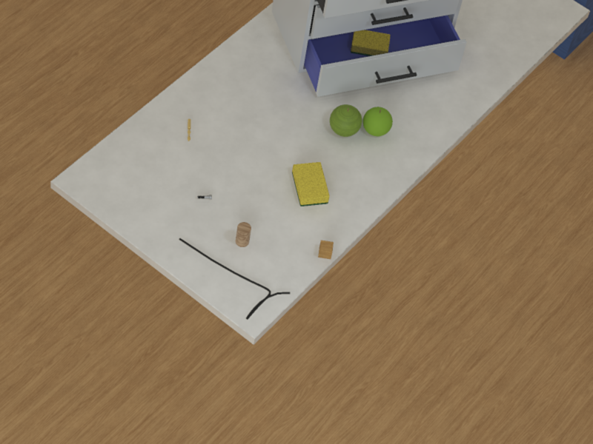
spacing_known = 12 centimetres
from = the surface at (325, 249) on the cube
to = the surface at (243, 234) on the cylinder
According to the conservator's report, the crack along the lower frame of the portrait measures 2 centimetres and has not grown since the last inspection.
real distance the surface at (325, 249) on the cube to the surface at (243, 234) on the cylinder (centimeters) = 12
